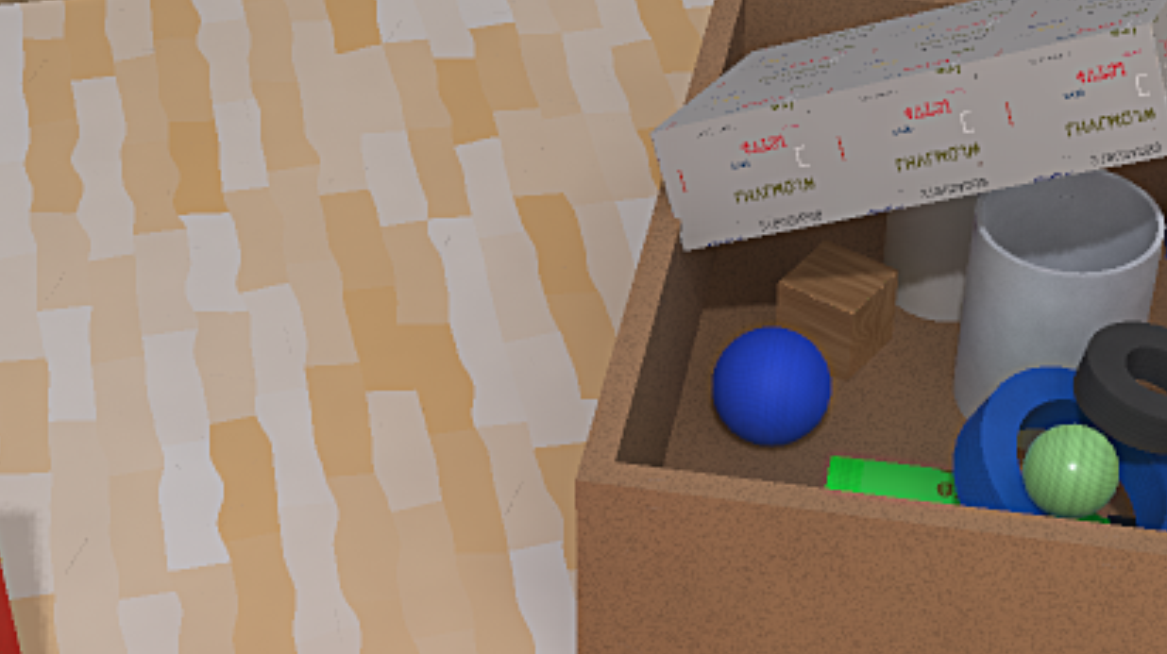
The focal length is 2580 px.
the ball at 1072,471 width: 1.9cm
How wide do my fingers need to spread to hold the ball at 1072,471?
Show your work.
Real size ≈ 1.9 cm (your figure)
There's nothing to calculate: the width is 1.9 cm.
